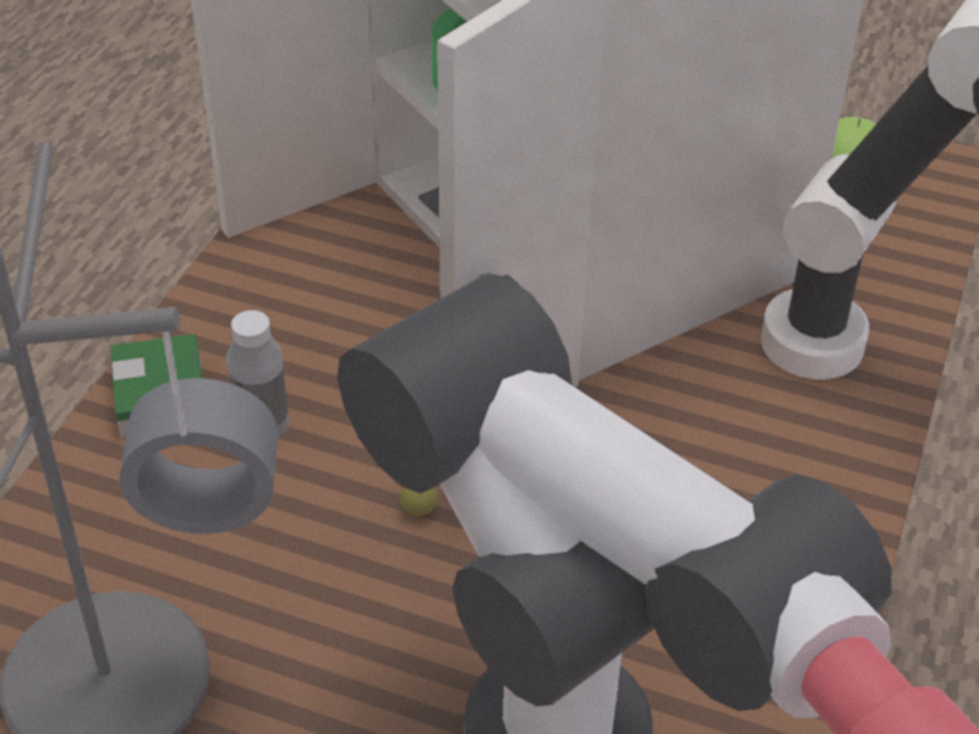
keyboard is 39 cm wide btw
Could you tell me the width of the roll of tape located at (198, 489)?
9.5 cm

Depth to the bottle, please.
128.2 cm

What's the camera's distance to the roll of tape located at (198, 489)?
106.4 cm

